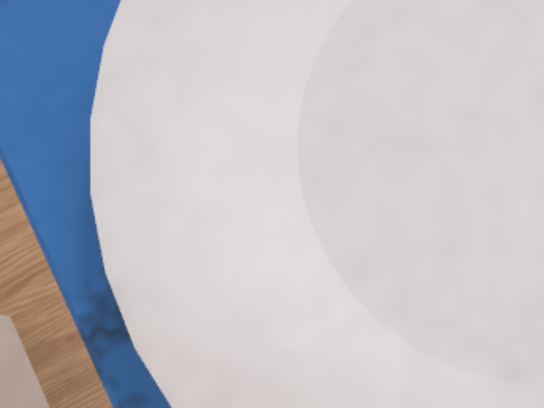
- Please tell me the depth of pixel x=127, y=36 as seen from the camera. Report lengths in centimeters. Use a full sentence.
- In camera coordinates, pixel x=127, y=36 has a depth of 20.2 centimetres.
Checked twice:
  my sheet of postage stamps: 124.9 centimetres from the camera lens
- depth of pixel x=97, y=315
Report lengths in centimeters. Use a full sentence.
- Measured from the camera, pixel x=97, y=315 is 20.5 centimetres away.
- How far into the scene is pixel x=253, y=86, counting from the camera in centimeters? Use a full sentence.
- The camera is separated from pixel x=253, y=86 by 20.4 centimetres.
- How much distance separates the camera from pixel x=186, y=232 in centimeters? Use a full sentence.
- Measured from the camera, pixel x=186, y=232 is 19.1 centimetres away.
